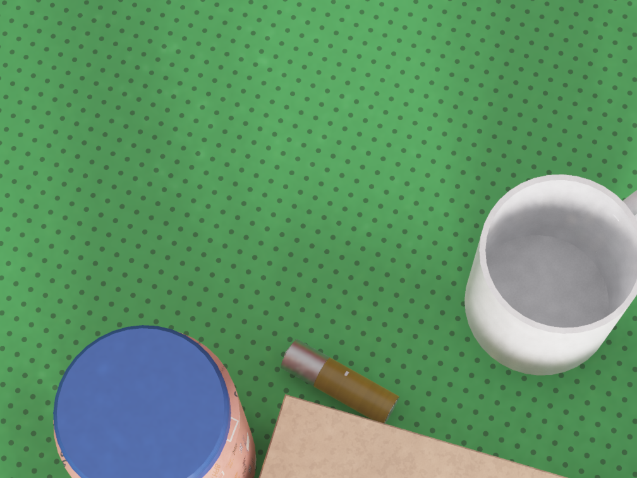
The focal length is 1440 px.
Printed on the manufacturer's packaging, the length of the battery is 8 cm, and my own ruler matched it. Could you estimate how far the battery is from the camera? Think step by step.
Real size = 8.0 cm (from the question)
Opposite edges: (285, 351), (392, 411)
Size in the image = sqrt((392 - 285)**2 + (411 - 351)**2) = 123 px
Depth = focal length * real size / size in the image = 1440 * 8.0 / 123 = 93.7 cm
